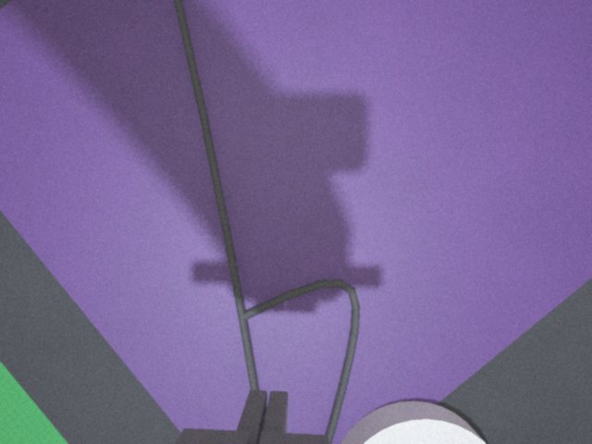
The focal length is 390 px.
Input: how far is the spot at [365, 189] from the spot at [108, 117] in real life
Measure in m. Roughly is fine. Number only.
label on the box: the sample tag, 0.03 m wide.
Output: 0.18
